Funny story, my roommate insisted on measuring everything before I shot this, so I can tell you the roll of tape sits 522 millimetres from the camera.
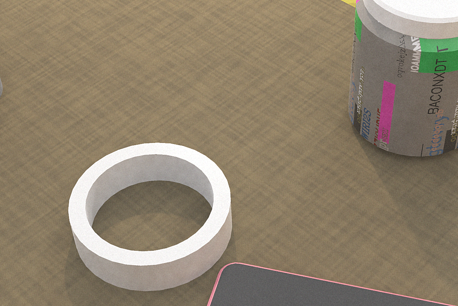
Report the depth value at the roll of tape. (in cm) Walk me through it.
Depth ≈ 52.2 cm, as given
No estimate is needed, so the answer is 52.2 cm.
